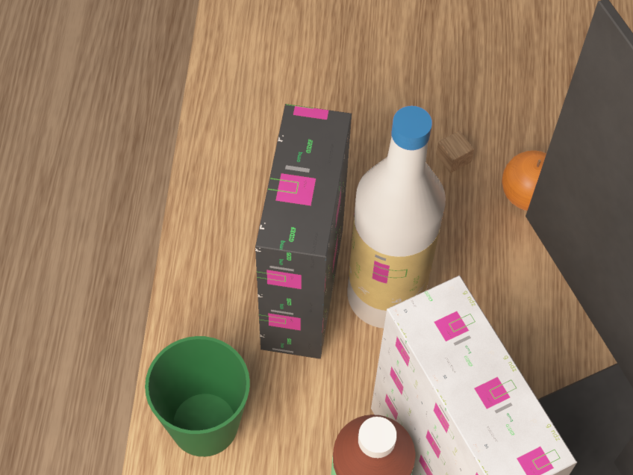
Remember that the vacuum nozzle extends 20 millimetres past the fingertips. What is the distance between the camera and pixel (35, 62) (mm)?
2272 millimetres.

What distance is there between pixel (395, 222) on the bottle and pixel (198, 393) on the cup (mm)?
270 millimetres.

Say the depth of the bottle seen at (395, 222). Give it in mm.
1037 millimetres.

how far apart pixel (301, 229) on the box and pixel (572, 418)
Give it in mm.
334 millimetres.

